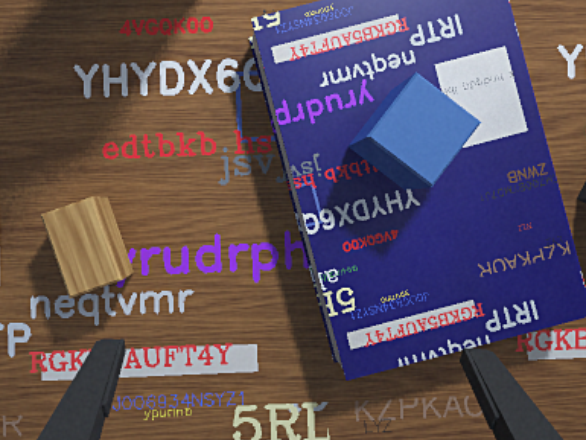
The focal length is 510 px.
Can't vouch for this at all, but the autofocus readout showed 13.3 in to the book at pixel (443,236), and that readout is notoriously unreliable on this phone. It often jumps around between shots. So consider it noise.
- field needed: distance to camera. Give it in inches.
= 10.4
